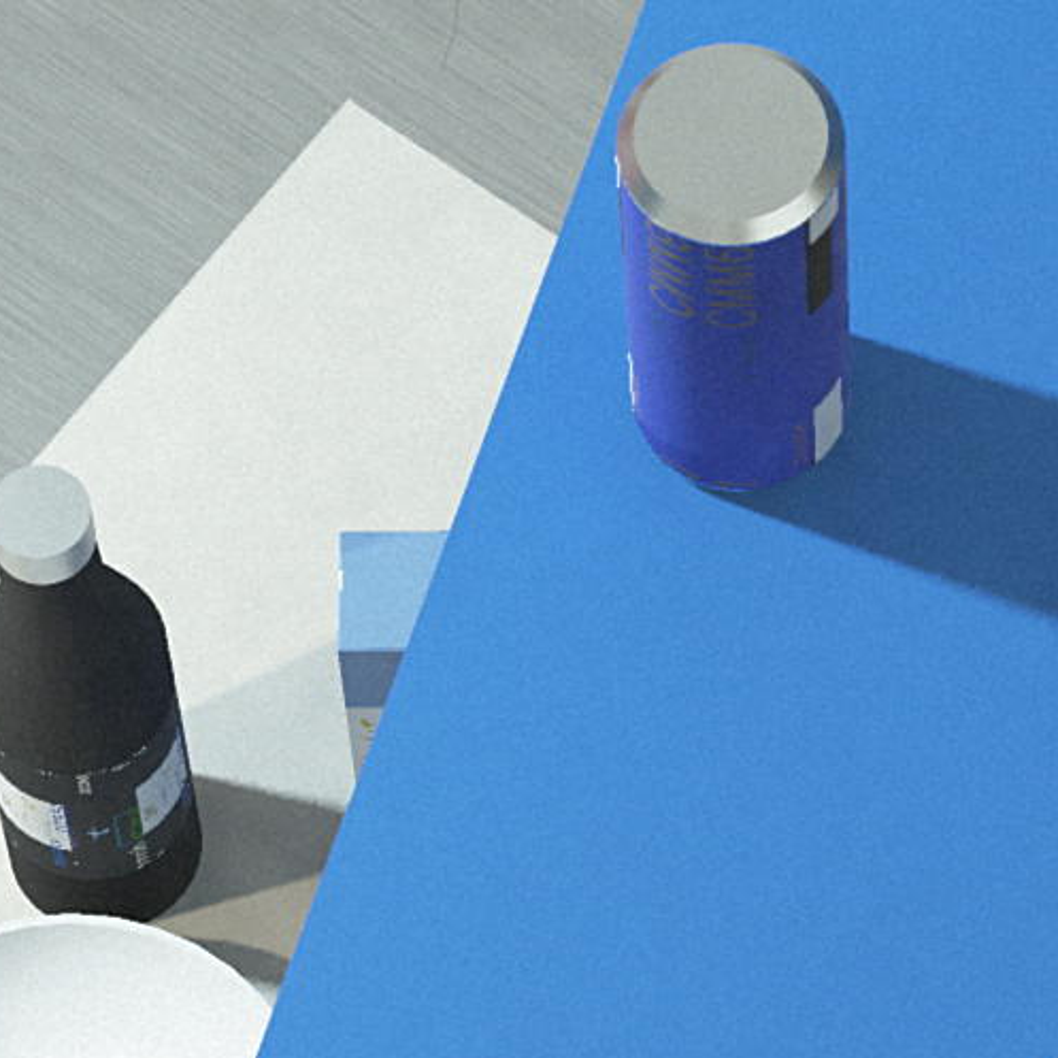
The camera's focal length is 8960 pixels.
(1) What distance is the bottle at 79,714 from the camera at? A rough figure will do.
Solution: around 2.6m
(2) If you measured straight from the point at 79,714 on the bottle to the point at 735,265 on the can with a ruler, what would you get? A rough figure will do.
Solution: around 0.6m
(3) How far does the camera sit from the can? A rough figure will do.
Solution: around 2.1m
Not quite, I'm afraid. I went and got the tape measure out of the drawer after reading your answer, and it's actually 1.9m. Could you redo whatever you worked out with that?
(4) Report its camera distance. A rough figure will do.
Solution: 1.9m
